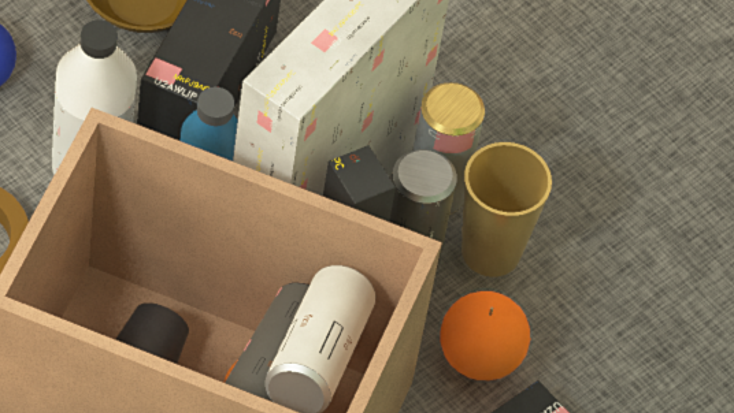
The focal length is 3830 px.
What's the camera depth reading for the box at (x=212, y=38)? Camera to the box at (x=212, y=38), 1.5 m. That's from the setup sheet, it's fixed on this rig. 1.5 m
